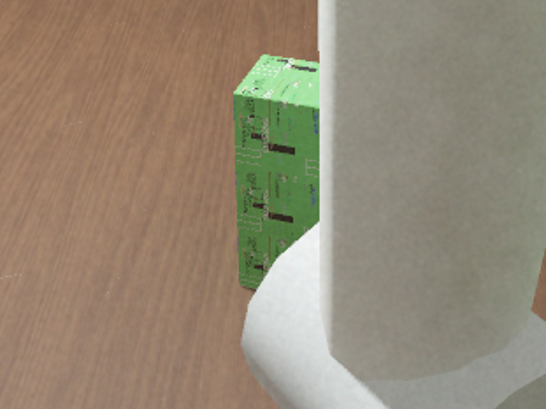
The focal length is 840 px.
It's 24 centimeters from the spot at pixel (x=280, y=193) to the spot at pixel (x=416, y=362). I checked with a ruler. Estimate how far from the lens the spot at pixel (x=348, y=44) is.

about 17.3 centimeters

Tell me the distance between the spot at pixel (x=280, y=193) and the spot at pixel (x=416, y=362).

24 centimeters

